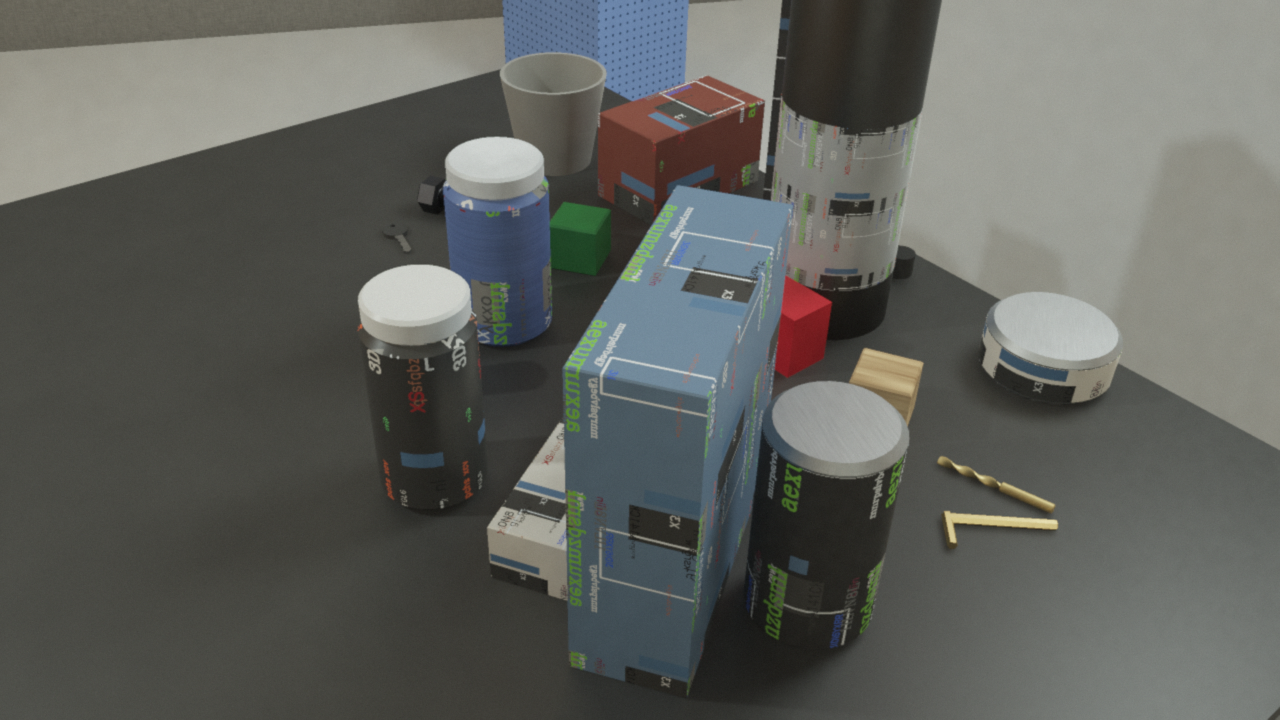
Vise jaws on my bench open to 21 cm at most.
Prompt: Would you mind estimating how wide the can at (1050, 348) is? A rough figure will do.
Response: 8 cm

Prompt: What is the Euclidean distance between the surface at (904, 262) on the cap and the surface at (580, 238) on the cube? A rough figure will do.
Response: 24 cm

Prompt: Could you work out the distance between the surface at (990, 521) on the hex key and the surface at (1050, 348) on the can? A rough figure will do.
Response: 14 cm

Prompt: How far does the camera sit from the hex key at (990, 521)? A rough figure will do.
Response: 64 cm

